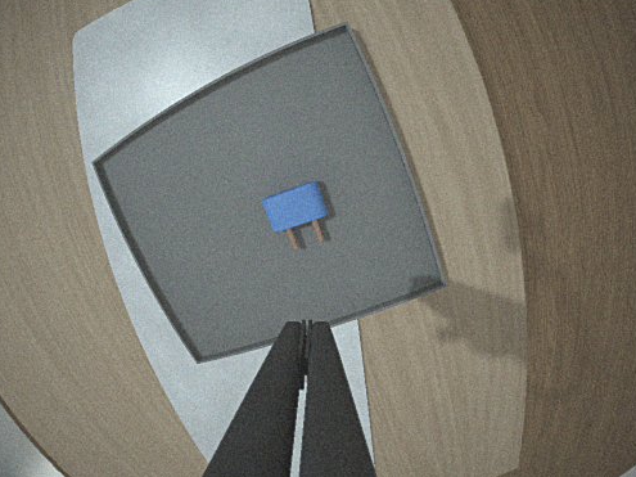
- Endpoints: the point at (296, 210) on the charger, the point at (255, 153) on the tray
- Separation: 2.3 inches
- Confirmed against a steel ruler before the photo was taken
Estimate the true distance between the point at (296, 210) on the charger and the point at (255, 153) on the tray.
2.3 inches

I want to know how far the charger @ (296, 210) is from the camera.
9.6 inches

